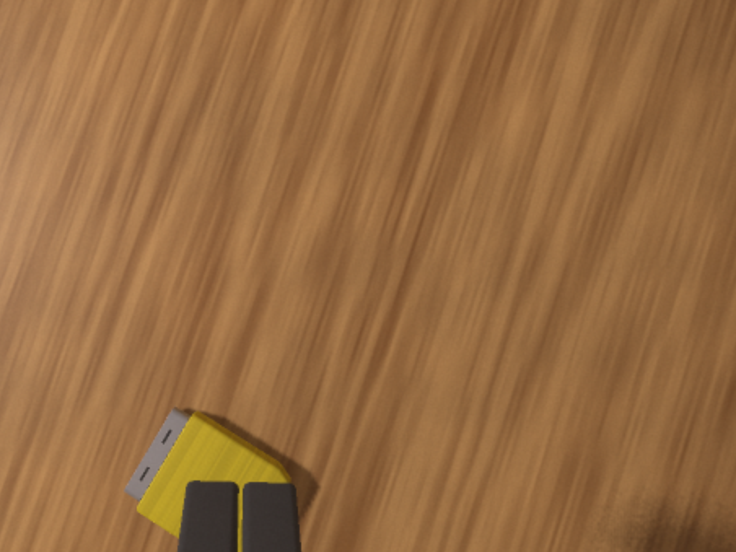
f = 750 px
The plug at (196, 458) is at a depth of 26 cm.
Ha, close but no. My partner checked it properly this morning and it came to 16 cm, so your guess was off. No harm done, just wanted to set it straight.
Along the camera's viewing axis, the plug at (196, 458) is 16 cm out.
